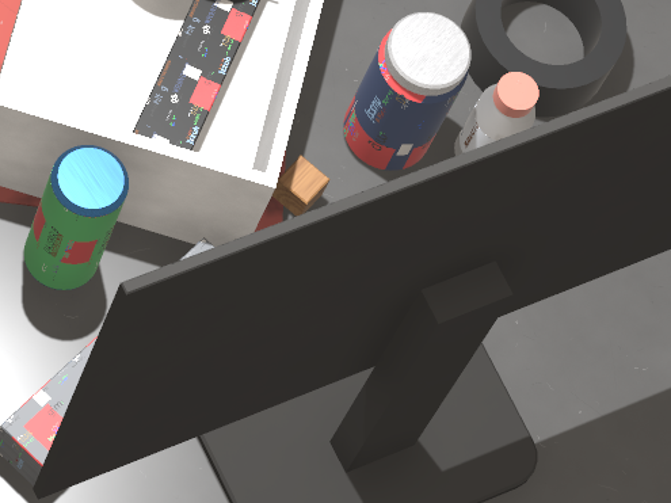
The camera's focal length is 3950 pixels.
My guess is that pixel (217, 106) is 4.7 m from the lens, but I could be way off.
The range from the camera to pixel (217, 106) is 2.8 m.
